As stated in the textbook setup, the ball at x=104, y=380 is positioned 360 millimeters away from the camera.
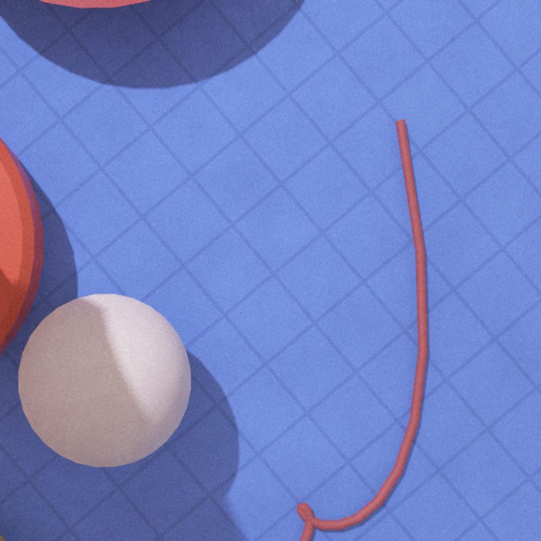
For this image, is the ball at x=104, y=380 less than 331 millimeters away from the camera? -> No
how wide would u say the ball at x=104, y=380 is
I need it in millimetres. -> 80 millimeters
